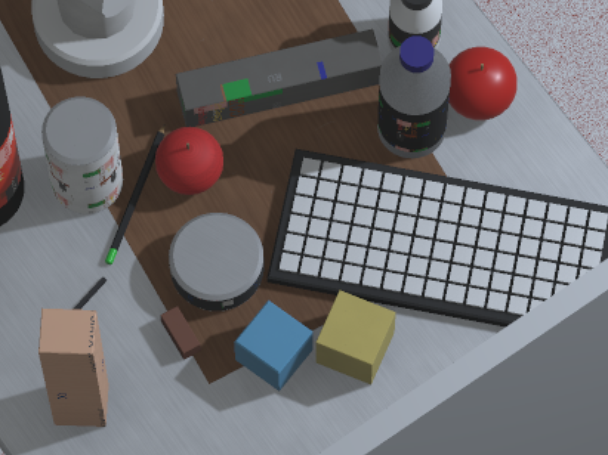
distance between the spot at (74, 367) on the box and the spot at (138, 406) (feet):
0.5
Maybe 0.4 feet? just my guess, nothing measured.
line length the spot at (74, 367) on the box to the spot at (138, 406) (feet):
0.5
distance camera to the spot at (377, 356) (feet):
9.9
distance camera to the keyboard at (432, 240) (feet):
10.1
